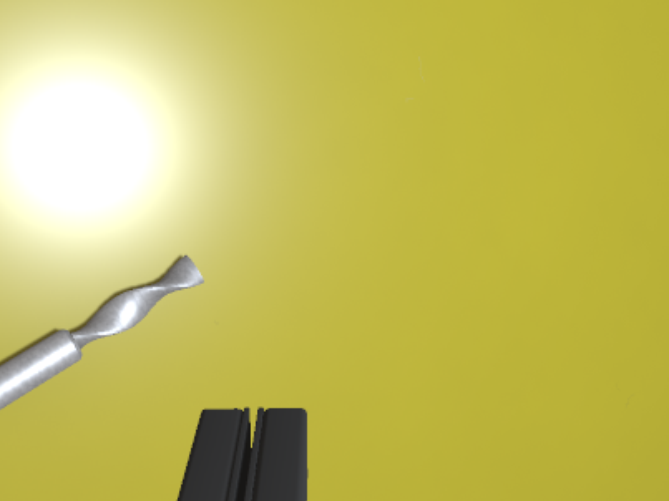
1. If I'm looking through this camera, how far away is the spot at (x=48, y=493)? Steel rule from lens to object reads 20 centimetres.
It's 20 centimetres.
